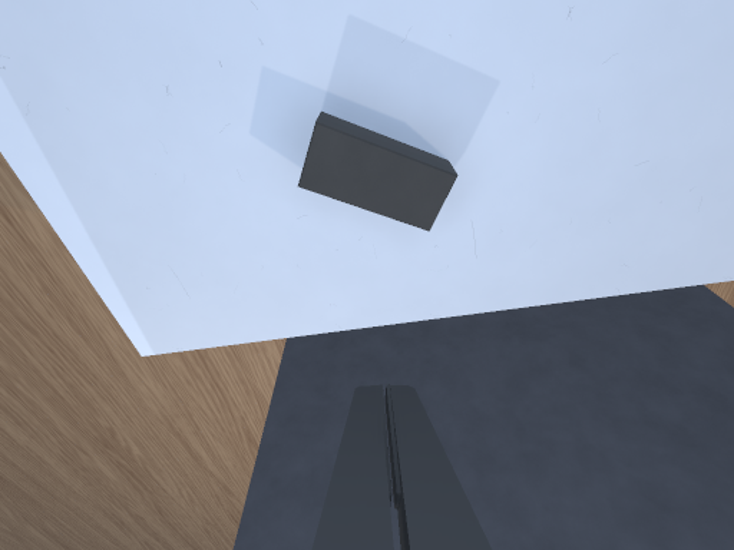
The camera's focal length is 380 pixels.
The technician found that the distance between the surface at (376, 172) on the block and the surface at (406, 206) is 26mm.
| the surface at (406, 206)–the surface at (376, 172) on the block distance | 26mm |
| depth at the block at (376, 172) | 200mm |
